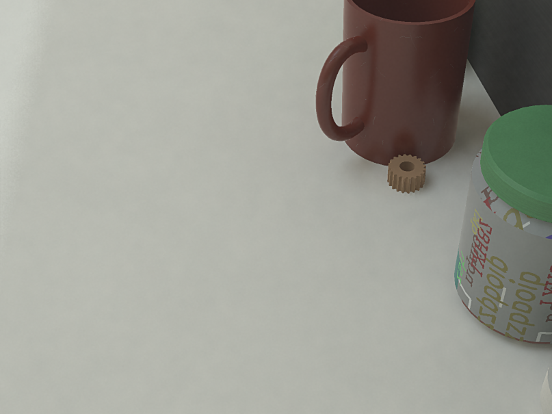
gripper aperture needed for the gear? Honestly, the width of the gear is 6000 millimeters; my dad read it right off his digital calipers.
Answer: It looks closer to 24 millimeters, so I'd double-check that 6000 millimeters.
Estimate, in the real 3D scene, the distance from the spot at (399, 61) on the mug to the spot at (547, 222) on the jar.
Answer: 152 millimeters.
